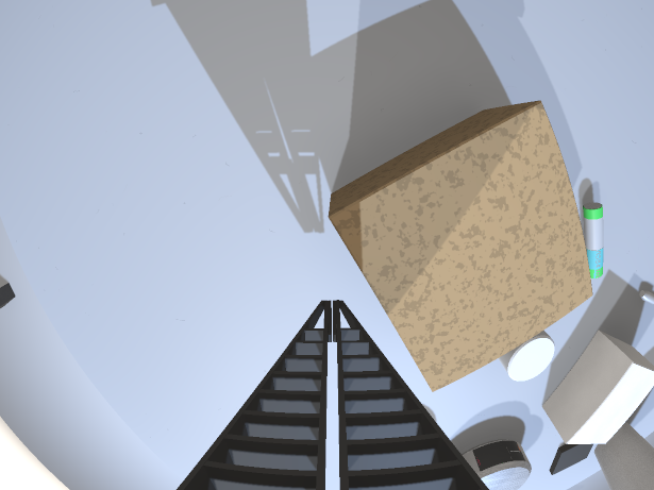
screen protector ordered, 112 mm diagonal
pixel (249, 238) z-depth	175 mm.
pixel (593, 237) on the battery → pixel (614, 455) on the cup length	316 mm.
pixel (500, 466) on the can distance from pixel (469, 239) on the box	227 mm.
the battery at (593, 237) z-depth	155 mm.
